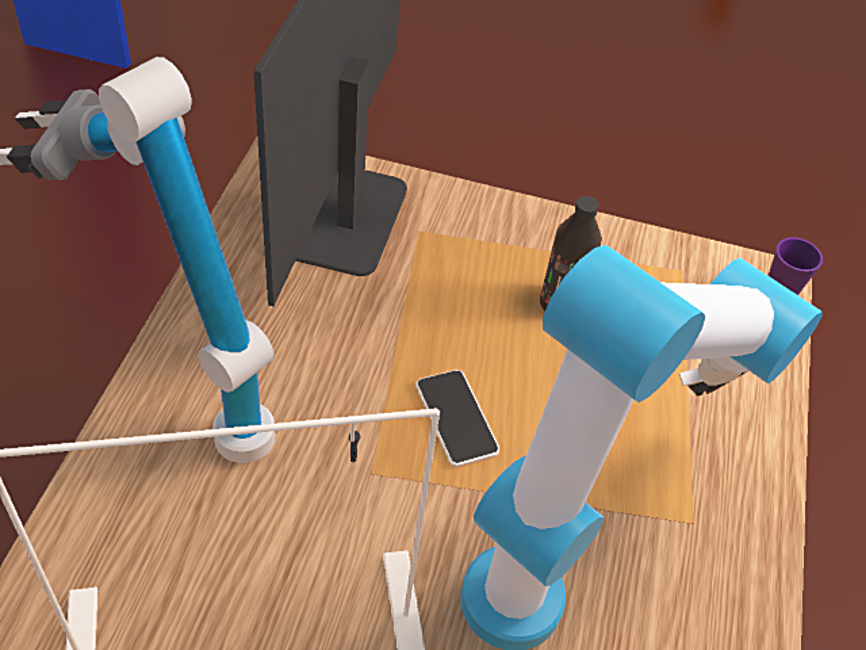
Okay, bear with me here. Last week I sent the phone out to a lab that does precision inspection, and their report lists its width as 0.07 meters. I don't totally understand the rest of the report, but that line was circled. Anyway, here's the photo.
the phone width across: 0.07 meters
